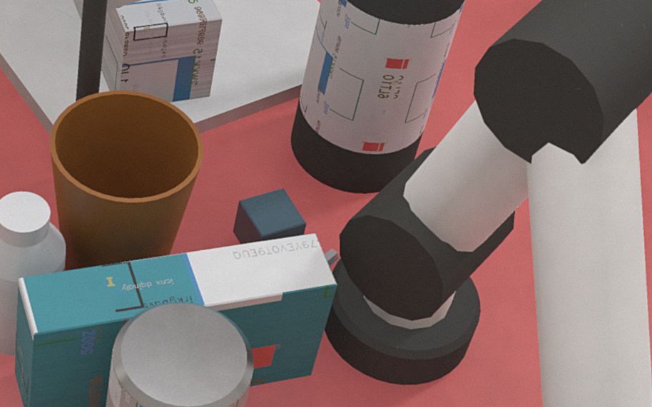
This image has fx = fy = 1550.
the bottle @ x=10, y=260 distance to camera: 86.1cm
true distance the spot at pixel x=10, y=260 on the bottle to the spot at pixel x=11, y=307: 3.5cm
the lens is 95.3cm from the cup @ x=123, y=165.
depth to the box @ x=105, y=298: 84.3cm
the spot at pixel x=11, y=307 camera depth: 88.2cm
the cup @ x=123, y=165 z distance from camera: 95.3cm
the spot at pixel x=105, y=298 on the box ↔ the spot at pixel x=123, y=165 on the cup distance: 13.3cm
